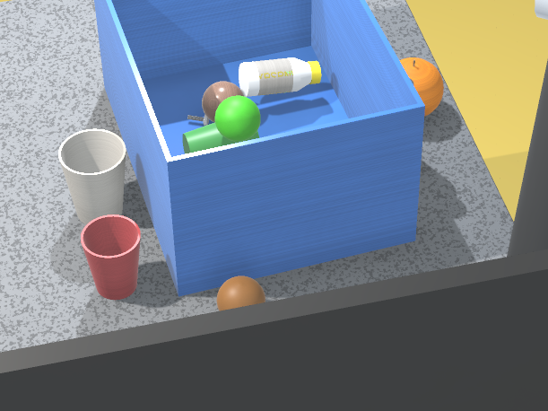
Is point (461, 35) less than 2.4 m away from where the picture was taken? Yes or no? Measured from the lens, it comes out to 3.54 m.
no
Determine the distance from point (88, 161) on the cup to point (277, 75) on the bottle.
~0.28 m
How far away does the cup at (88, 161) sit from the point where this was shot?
~1.96 m
